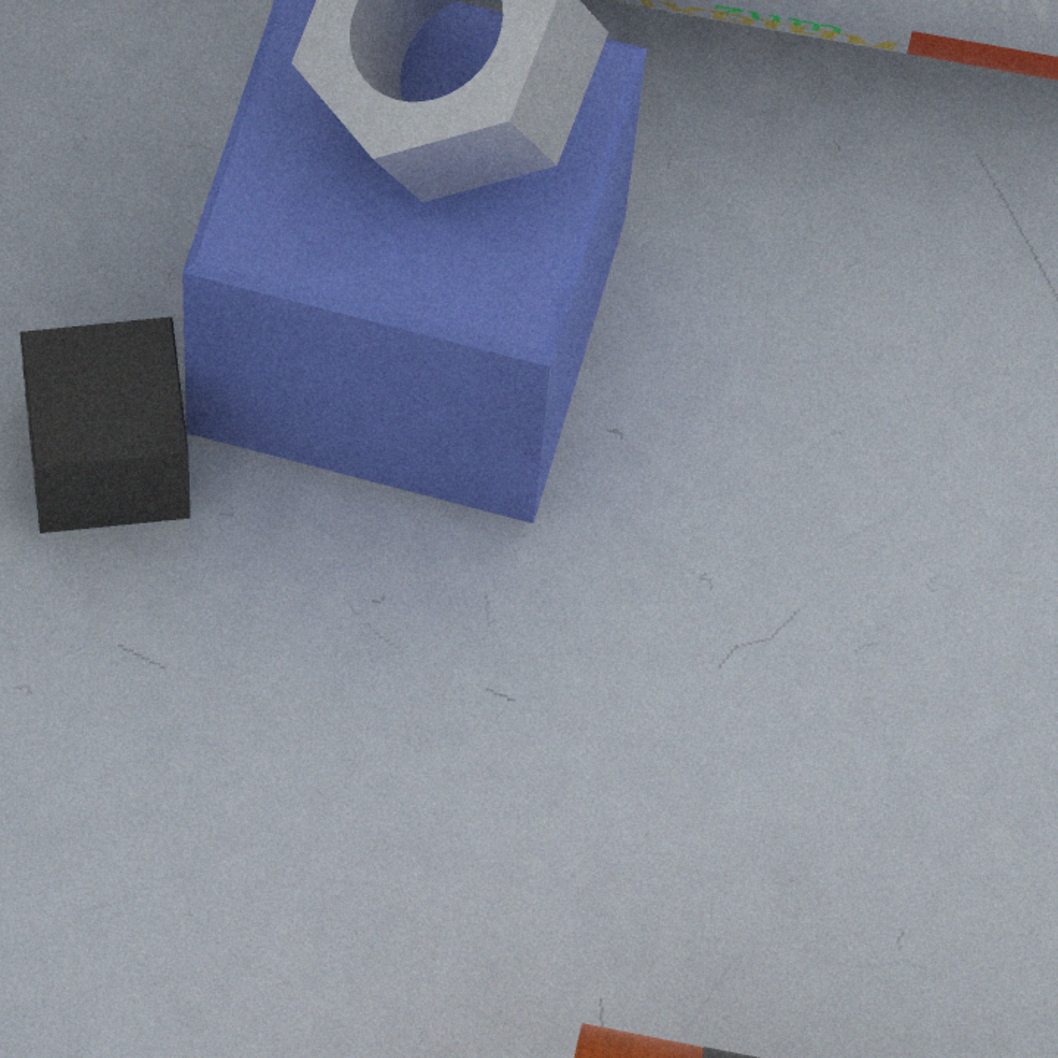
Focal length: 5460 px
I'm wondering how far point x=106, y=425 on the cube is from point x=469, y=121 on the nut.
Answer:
7.1 cm.
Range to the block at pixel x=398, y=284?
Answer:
69.6 cm.
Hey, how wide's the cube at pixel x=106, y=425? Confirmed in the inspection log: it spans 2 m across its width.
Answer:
That 2 m doesn't fit this picture. I'd estimate 2 cm.
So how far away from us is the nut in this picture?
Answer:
68 cm.
